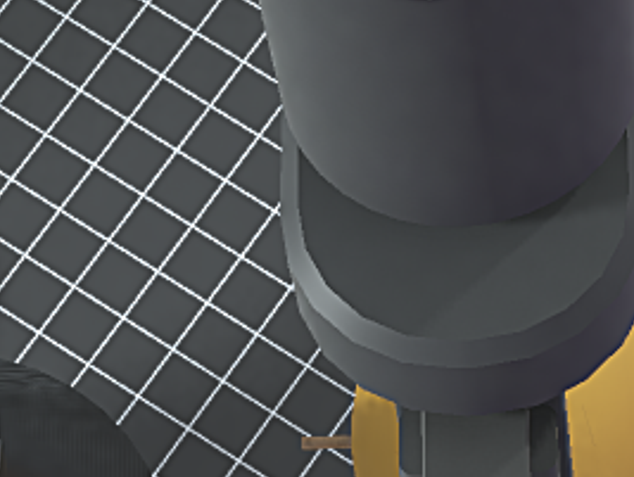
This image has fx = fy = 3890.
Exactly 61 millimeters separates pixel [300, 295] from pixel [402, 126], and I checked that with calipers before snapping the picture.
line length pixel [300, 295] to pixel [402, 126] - 61 millimeters
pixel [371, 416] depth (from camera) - 918 millimeters
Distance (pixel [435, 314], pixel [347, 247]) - 23 millimeters
